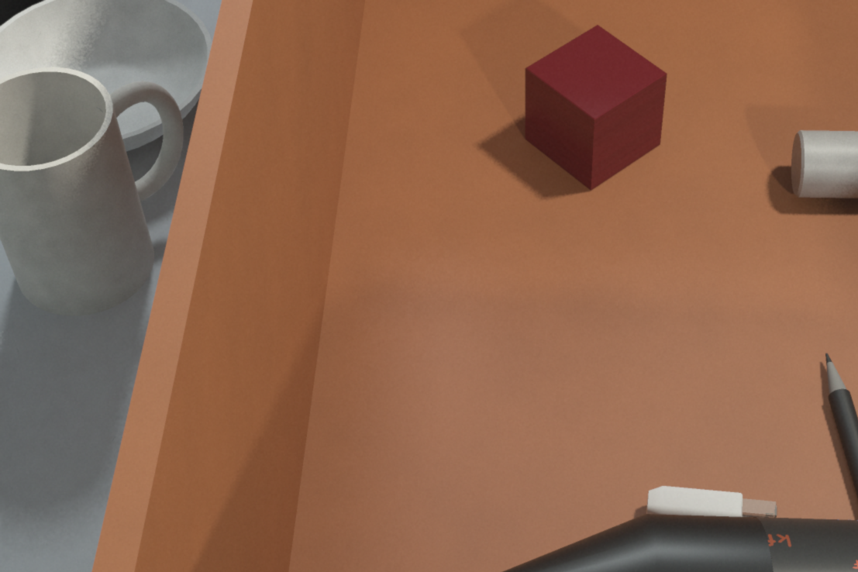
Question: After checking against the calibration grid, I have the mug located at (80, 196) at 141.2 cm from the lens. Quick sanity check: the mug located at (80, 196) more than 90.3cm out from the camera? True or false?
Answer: True.

